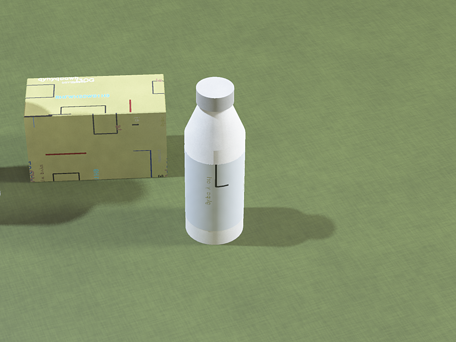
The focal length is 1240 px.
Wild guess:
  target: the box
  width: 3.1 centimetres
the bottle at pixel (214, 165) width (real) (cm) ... 4.8
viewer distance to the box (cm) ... 107.5
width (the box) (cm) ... 12.1
